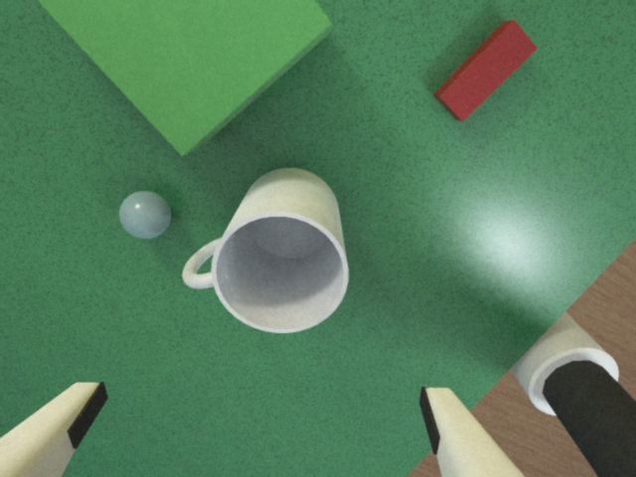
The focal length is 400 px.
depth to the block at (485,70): 29.4 centimetres.
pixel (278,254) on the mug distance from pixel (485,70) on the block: 22.4 centimetres.
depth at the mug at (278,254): 36.9 centimetres.
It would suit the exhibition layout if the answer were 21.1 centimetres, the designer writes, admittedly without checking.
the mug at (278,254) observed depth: 36.9 centimetres.
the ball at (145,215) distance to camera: 31.9 centimetres.
